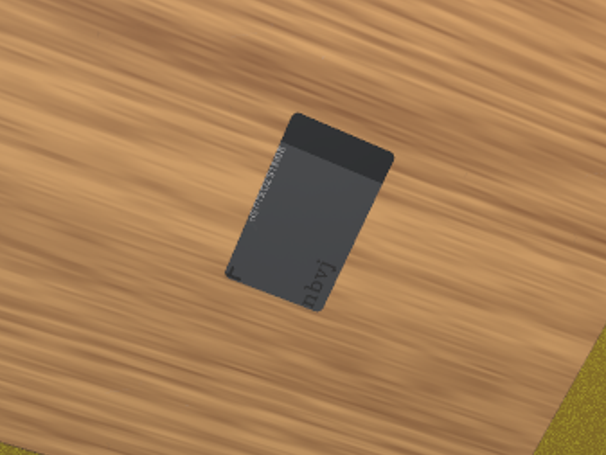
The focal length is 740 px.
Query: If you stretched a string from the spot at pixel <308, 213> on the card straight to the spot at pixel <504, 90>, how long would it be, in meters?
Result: 0.106 metres
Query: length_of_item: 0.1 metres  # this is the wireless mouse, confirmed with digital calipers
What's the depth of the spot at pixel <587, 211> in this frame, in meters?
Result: 0.392 metres
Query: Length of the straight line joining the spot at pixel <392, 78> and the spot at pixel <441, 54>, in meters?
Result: 0.024 metres
